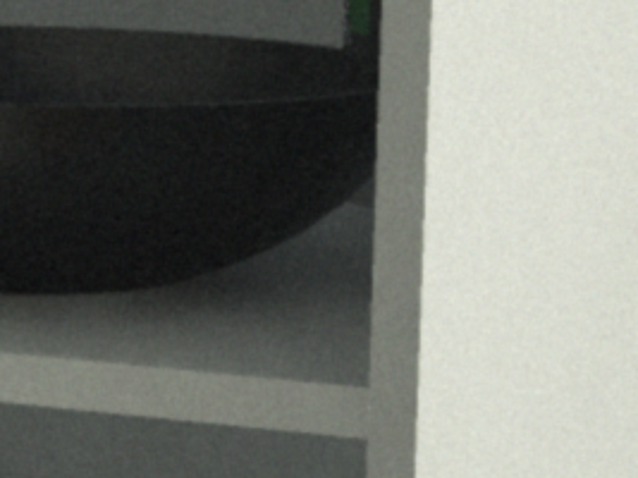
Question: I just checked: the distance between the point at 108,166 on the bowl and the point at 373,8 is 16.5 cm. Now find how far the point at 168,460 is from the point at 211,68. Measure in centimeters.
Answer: 20.5 cm

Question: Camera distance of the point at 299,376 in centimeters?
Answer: 60 cm

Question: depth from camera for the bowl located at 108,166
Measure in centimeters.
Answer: 63.1 cm

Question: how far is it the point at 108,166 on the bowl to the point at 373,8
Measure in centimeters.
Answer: 16.5 cm

